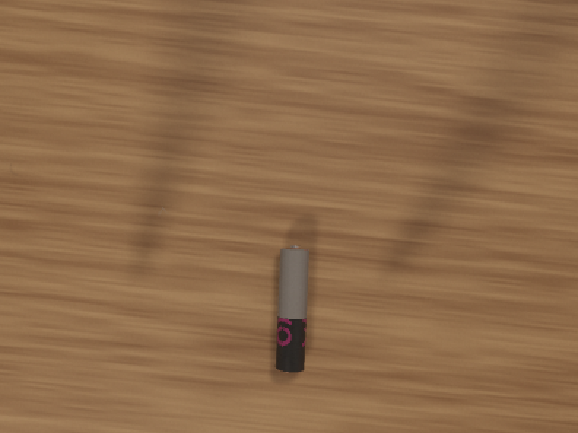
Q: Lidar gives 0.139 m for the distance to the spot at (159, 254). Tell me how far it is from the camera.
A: It's 0.139 m, as stated.
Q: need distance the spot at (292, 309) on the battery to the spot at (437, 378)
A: I get 0.051 m.
